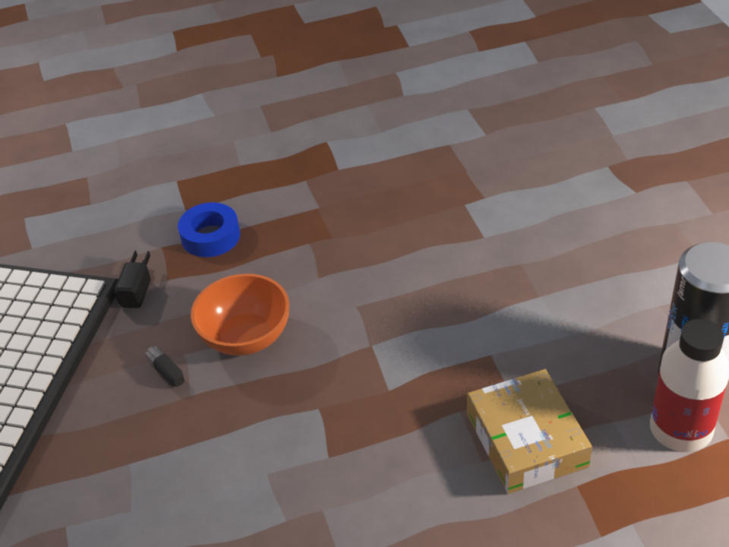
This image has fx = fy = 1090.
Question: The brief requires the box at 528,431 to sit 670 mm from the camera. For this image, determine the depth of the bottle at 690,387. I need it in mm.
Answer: Somewhere near 796 mm.

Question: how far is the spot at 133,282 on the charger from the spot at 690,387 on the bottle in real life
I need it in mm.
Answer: It comes to 492 mm.

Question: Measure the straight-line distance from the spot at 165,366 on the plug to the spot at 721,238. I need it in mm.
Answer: They're about 522 mm apart.

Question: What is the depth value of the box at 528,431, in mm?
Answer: About 838 mm from the camera.

